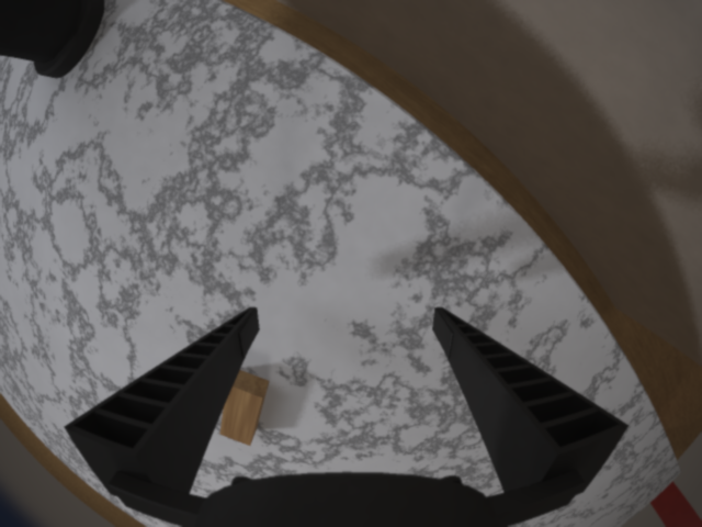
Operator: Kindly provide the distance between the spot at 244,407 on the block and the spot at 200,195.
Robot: Around 0.149 m.
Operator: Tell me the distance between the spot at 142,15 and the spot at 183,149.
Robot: Roughly 0.128 m in a straight line.
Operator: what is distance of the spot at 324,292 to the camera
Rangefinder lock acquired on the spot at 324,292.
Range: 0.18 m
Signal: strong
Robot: The depth is 0.18 m.
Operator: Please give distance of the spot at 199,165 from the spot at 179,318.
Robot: 0.107 m
